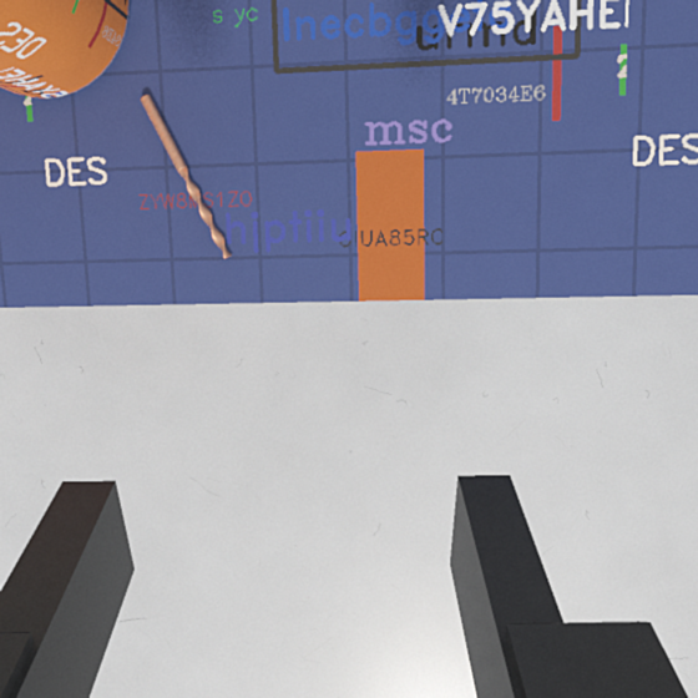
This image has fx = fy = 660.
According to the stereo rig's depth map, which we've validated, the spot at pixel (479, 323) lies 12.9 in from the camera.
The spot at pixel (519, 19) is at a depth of 12 in.
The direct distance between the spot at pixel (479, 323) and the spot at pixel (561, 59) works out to 5 in.
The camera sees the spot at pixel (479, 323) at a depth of 12.9 in.
